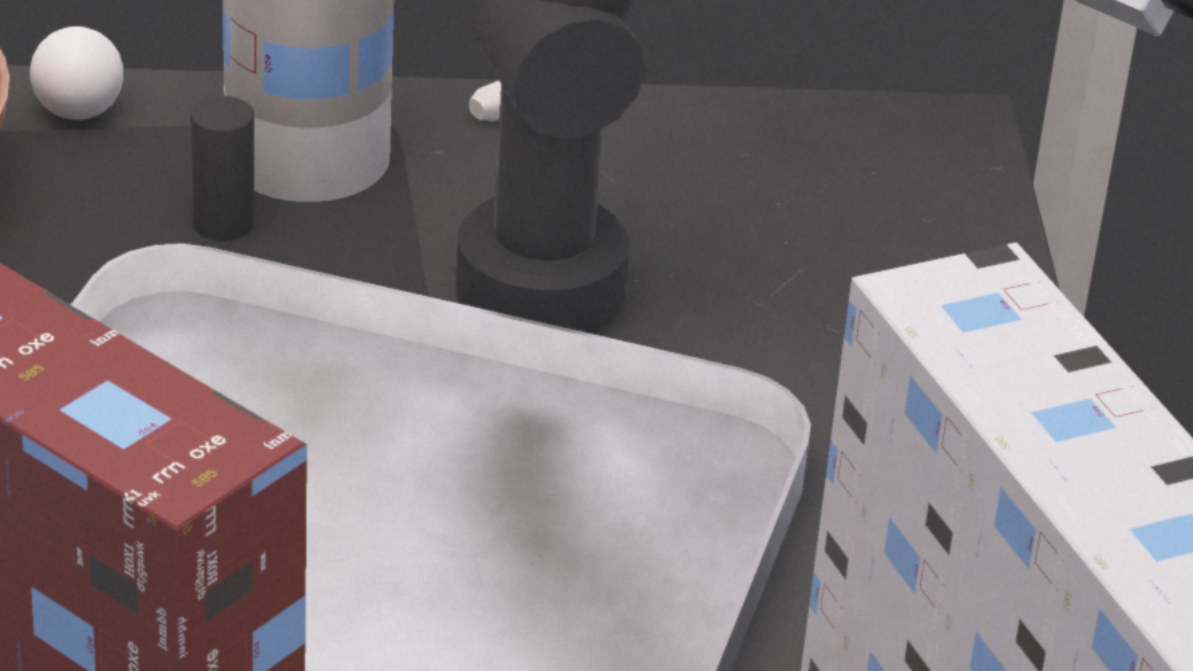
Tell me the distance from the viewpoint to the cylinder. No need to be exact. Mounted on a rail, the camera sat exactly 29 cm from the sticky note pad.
Its depth is about 142 cm.
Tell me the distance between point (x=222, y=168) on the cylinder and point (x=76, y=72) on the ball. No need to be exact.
Around 11 cm, point to point.
